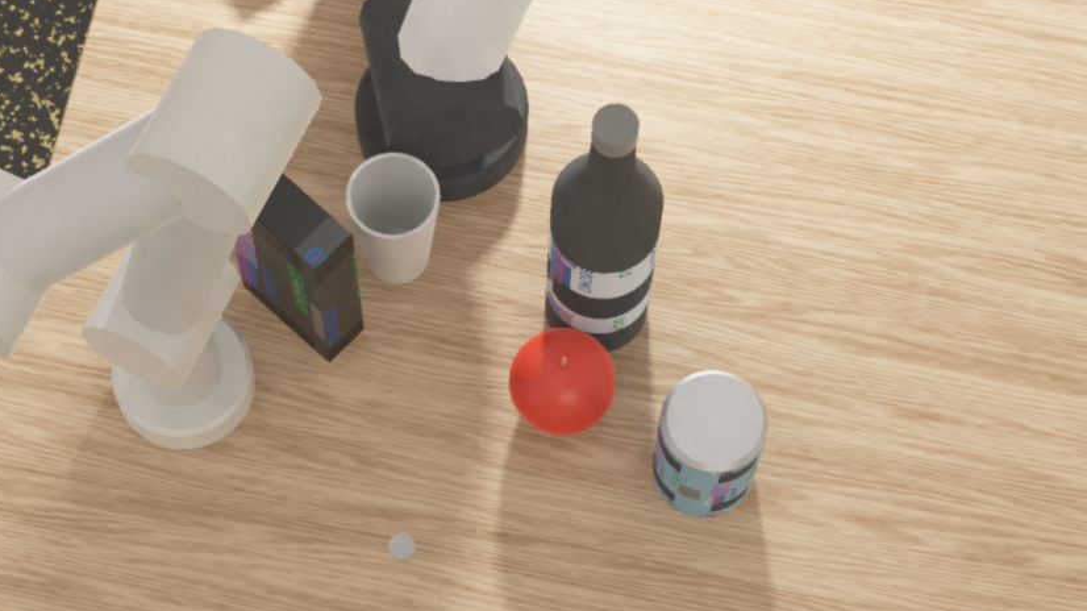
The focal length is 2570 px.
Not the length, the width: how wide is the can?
0.07 meters
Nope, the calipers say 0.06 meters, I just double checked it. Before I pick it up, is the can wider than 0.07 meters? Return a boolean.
False
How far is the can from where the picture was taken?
1.47 meters
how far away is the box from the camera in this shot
1.46 meters
